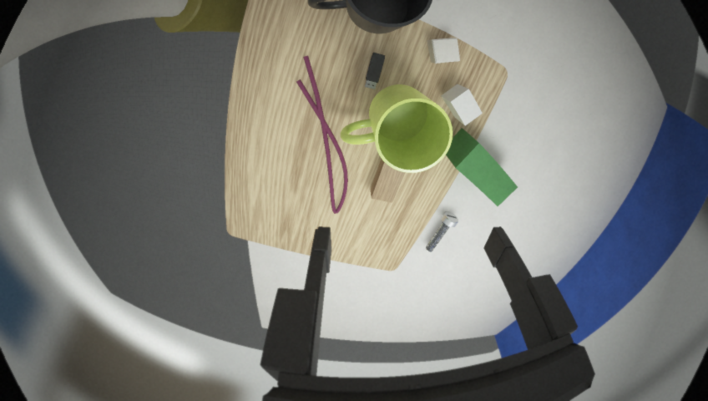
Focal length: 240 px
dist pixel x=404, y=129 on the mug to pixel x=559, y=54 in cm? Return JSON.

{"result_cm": 29.4}

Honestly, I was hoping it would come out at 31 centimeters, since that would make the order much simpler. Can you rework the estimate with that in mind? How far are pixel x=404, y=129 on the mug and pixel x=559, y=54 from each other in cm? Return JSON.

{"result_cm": 29.4}

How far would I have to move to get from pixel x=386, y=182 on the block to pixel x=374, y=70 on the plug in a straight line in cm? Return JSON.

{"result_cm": 15.2}

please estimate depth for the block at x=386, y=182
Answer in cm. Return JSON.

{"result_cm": 33}

